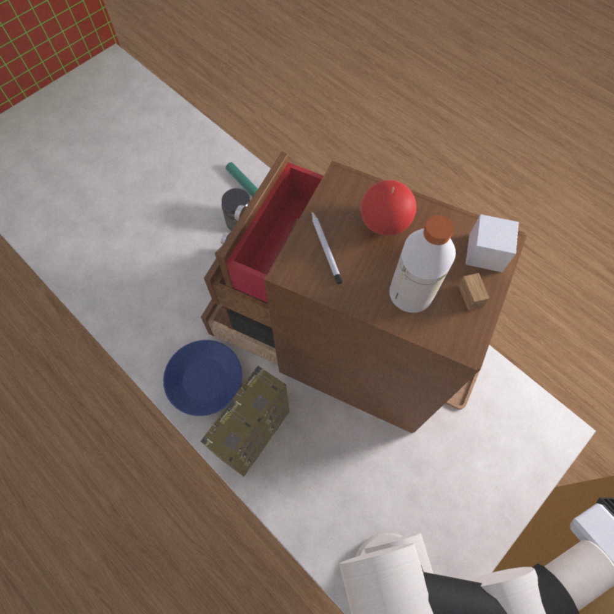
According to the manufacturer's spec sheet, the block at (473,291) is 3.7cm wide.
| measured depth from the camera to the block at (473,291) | 79.8cm |
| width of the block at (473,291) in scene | 3.7cm |
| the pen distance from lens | 85.6cm |
